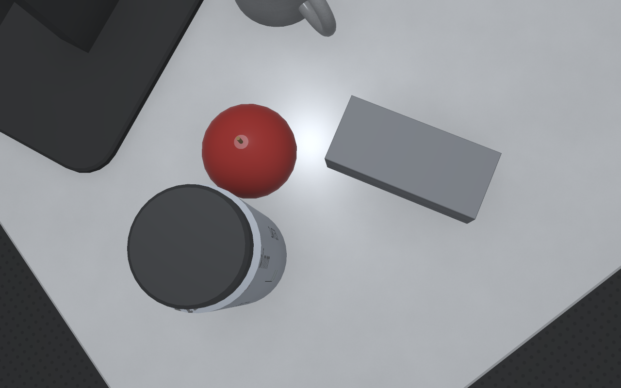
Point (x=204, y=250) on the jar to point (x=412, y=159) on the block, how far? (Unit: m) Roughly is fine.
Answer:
The straight-line distance between point (x=204, y=250) on the jar and point (x=412, y=159) on the block is 0.16 m.
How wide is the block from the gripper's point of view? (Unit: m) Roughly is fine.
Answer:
In reality, the block is 0.05 m wide.
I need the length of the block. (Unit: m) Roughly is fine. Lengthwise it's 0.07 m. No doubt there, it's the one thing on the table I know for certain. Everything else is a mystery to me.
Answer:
The longest visible dimension of the block is 0.07 m.
